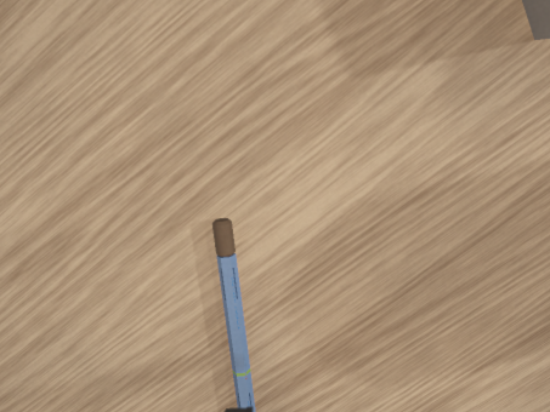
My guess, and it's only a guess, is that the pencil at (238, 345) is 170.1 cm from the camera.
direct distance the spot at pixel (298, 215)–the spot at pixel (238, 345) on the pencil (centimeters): 5.5
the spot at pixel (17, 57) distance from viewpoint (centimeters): 17.1
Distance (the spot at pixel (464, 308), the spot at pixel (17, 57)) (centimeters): 18.4
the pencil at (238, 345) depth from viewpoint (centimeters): 19.1
